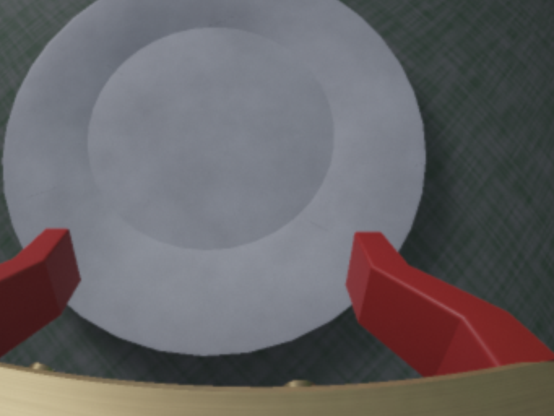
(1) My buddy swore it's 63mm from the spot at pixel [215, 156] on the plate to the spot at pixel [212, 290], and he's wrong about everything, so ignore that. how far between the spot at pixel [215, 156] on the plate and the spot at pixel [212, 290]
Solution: About 77mm.
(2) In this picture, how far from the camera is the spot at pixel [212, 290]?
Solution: About 196mm.
